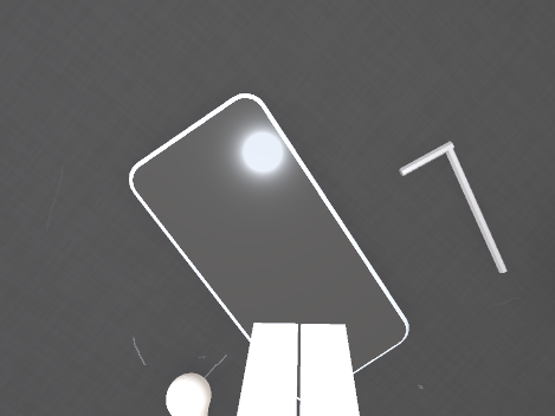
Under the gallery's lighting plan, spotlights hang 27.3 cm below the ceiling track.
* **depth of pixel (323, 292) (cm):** 19.5
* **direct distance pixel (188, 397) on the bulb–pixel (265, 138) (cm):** 12.6
